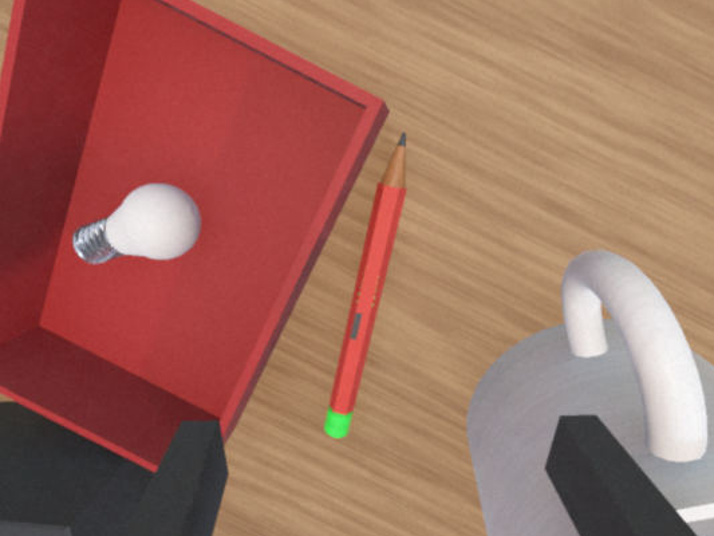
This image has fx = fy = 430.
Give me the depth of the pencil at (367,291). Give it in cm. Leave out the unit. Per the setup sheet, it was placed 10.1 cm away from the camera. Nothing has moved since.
10.1
